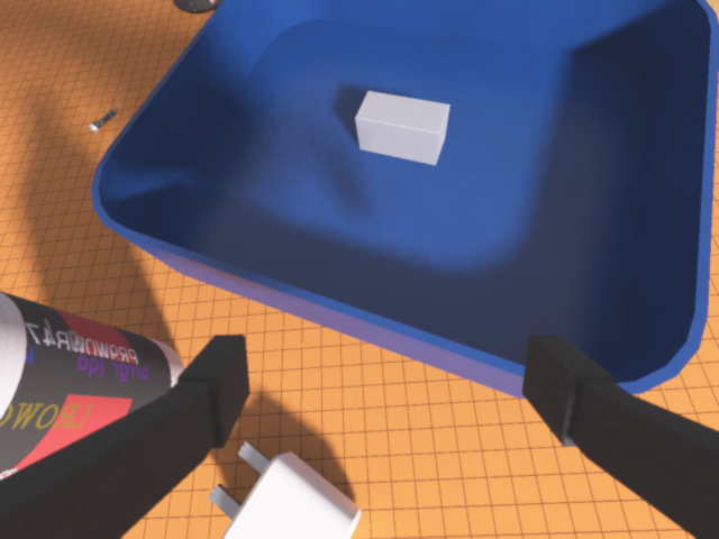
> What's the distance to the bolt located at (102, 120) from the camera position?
roughly 11.4 inches
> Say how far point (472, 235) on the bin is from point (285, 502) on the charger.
roughly 6.7 inches
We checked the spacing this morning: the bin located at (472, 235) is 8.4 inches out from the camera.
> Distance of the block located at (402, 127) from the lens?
roughly 8.5 inches
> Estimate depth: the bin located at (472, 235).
8.4 inches
